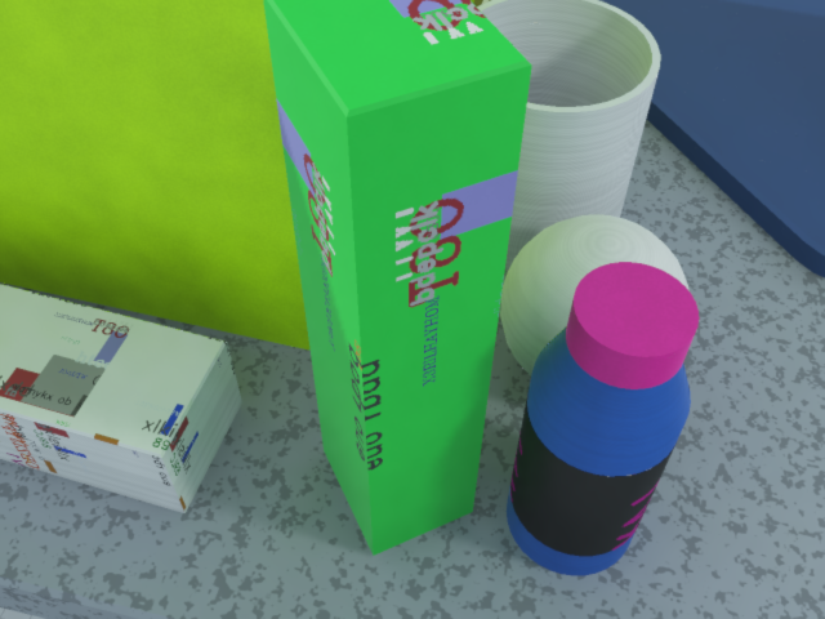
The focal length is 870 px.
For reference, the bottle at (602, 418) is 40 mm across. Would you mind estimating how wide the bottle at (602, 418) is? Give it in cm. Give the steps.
True span = 4.0 cm (as stated)
So the width is 4.0 cm.
